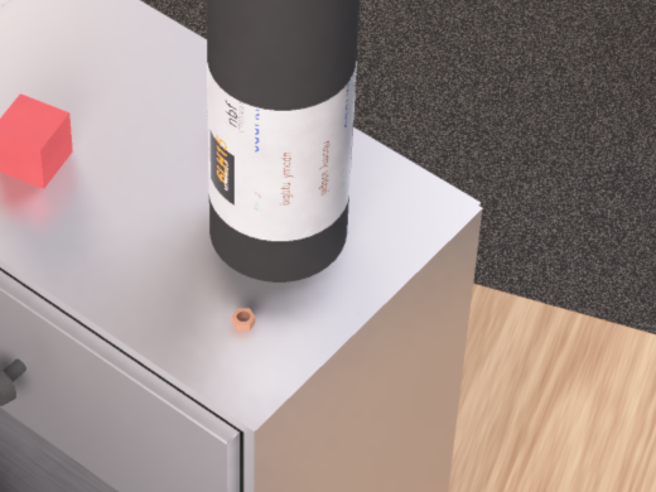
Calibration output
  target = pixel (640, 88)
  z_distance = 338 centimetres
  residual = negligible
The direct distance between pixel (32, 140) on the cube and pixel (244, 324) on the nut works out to 19 centimetres.
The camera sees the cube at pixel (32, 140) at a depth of 149 centimetres.
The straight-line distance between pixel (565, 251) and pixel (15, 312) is 178 centimetres.
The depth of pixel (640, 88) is 338 centimetres.
